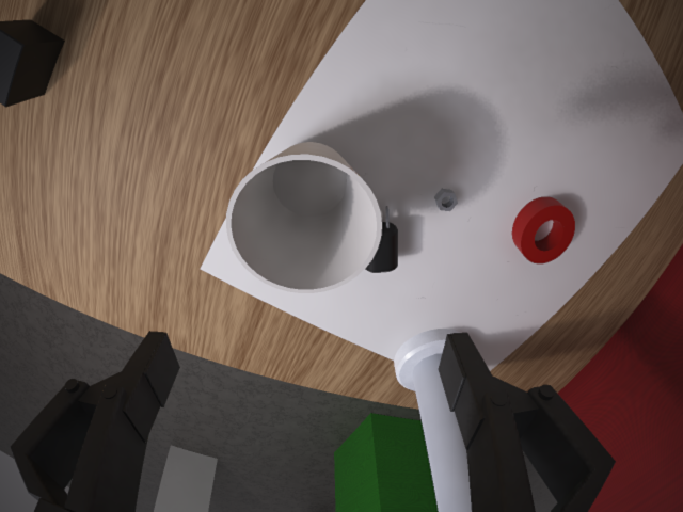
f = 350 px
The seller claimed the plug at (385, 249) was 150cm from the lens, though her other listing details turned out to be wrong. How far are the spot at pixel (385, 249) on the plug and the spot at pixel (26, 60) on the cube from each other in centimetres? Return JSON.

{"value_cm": 32.4}

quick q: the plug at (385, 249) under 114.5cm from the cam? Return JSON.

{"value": true}

